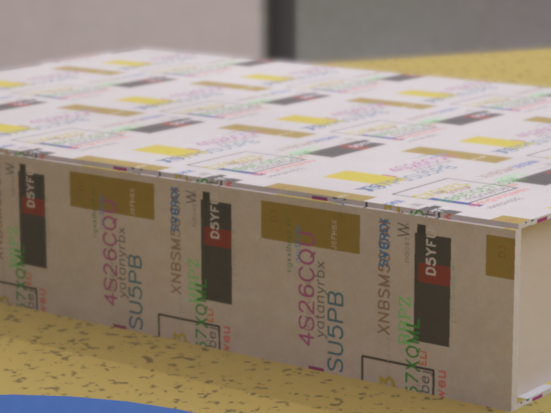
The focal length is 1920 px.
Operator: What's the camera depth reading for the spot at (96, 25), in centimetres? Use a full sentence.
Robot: The spot at (96, 25) is at a depth of 324.3 cm.
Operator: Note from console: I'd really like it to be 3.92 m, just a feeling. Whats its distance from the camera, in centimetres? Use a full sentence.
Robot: Measured from the camera, the spot at (96, 25) is 324.3 cm away.
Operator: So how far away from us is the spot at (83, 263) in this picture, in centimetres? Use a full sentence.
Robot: The range from the camera to the spot at (83, 263) is 40.1 cm.
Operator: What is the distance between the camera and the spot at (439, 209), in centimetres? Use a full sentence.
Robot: The spot at (439, 209) sits 34.8 cm from the camera.
